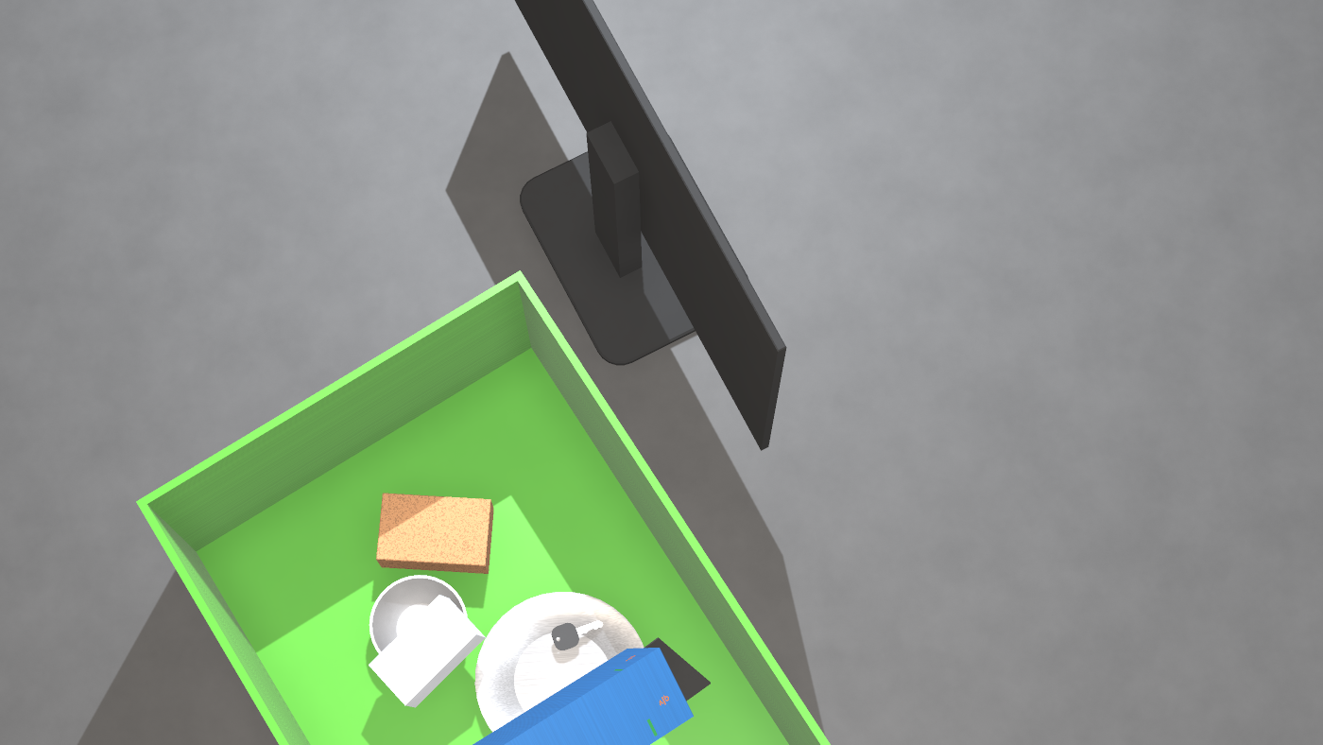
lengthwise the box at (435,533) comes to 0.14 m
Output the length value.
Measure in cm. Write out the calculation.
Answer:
True span = 14.0 cm, as given
There's nothing to calculate: the length is 14.0 cm.
